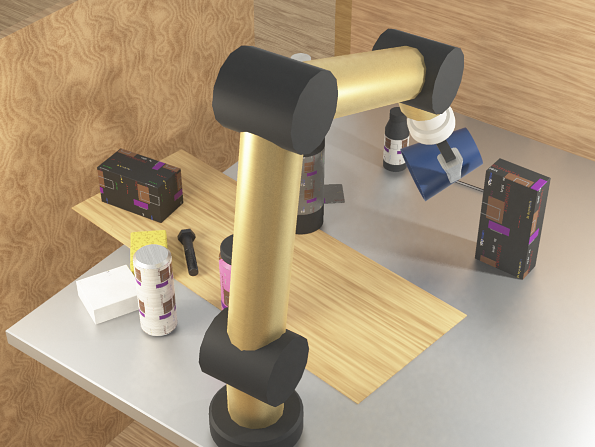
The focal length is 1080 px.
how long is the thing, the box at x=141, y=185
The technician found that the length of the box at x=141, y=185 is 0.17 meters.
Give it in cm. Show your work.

Physical size ≈ 17.0 cm (given)
No estimate is needed, so the answer is 17.0 cm.
